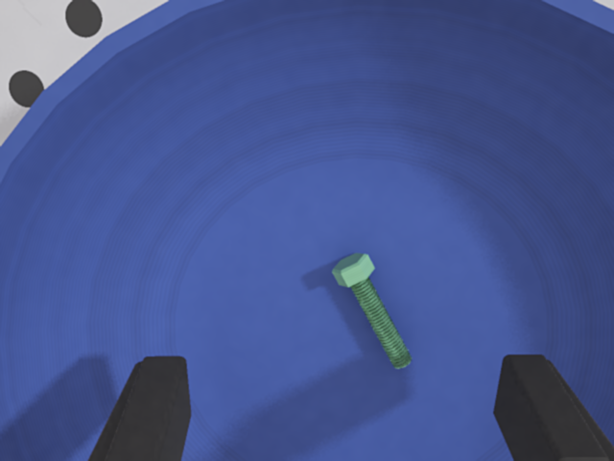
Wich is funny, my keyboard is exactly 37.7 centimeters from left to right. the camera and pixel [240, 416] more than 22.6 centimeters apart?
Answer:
Nope.
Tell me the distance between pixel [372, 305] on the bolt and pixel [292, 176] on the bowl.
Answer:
3.4 centimeters.
